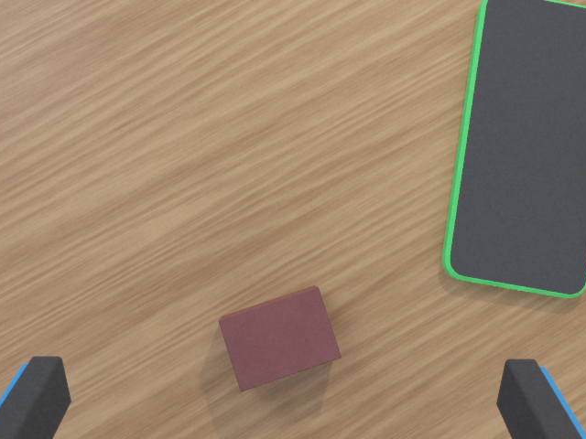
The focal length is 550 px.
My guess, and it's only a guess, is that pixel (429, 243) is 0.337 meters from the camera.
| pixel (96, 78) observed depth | 0.281 meters. |
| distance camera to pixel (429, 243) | 0.282 meters. |
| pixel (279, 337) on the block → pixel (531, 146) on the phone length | 0.159 meters. |
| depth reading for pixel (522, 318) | 0.282 meters. |
